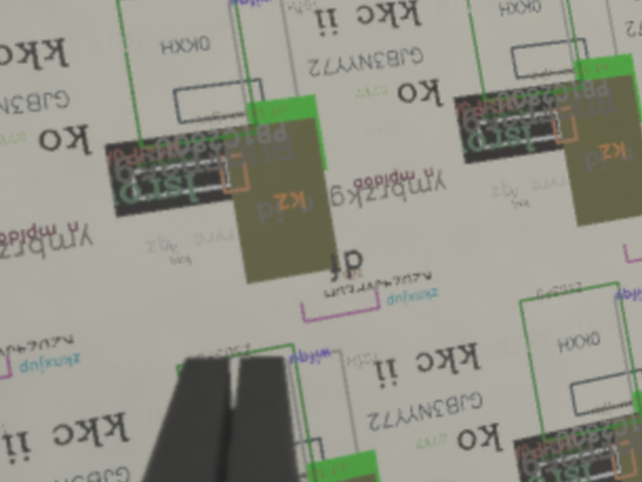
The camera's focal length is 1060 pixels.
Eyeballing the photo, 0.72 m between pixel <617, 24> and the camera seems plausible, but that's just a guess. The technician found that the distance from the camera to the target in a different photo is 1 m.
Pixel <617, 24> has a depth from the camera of 0.204 m.
